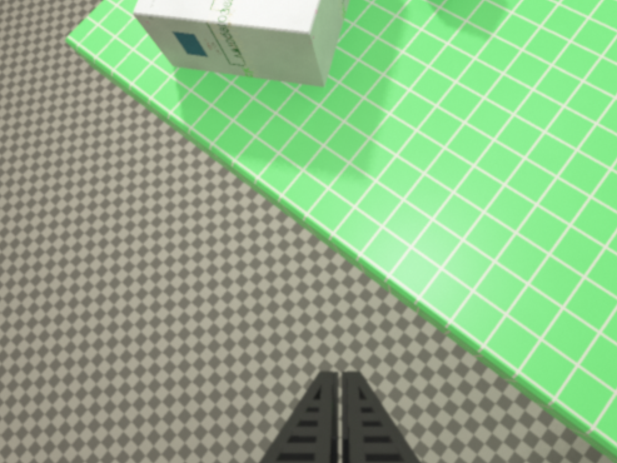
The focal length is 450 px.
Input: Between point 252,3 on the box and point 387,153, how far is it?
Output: About 9.5cm.
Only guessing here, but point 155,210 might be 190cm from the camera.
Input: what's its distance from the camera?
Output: About 109.3cm.
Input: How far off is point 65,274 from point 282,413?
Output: About 61.4cm.
